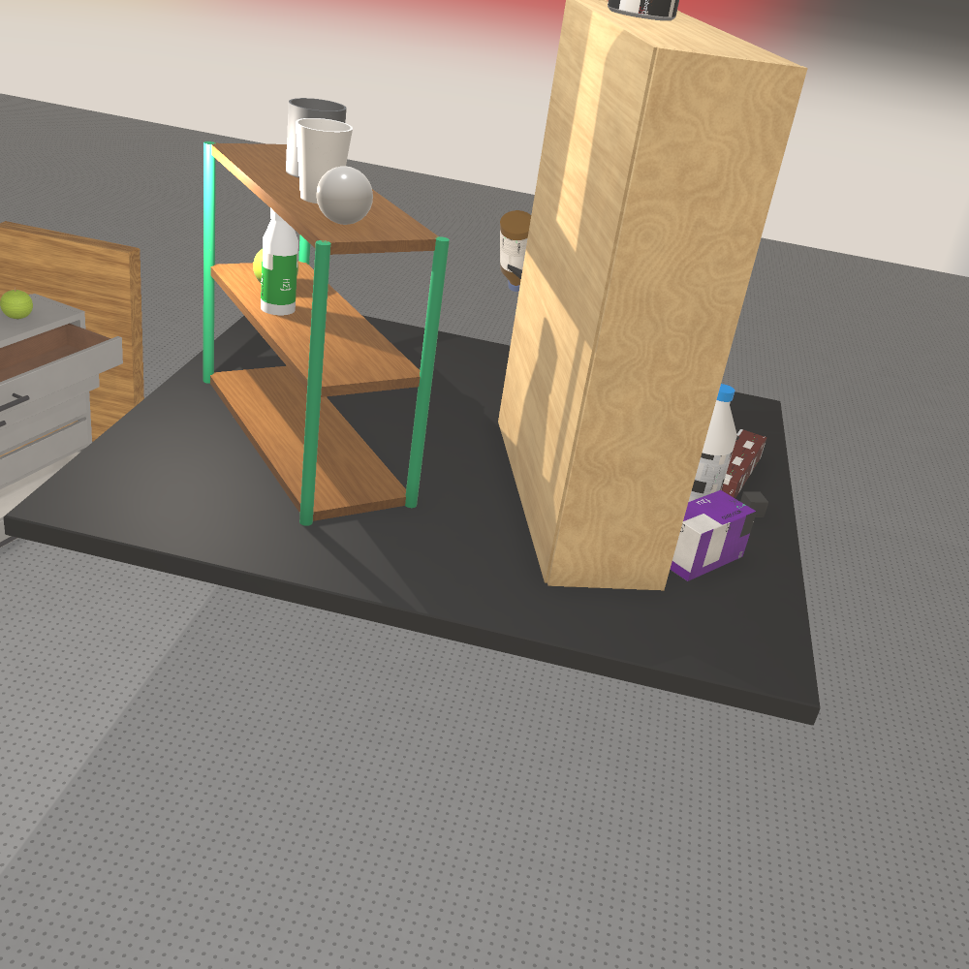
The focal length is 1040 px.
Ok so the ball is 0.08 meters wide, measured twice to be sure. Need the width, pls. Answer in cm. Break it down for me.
Real span ≈ 8.0 cm, as given
Answer: 8.0 cm
